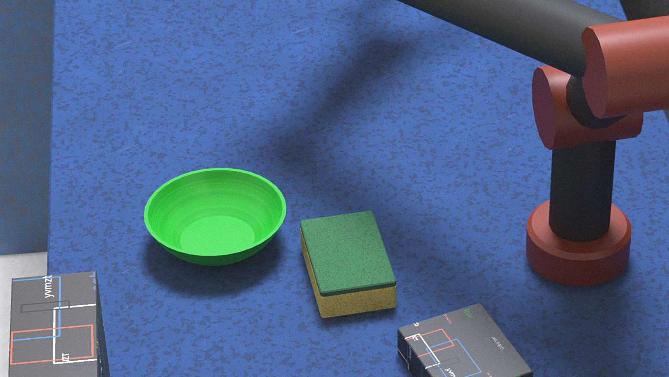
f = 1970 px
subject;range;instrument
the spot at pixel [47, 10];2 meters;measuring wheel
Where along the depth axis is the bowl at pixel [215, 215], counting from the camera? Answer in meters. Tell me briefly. The camera is 1.3 meters from the bowl at pixel [215, 215].
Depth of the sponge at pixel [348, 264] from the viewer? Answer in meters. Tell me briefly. The depth is 1.2 meters.
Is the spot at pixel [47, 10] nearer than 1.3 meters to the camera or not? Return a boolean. false
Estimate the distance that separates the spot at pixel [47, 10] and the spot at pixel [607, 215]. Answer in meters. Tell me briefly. It comes to 1 meter.
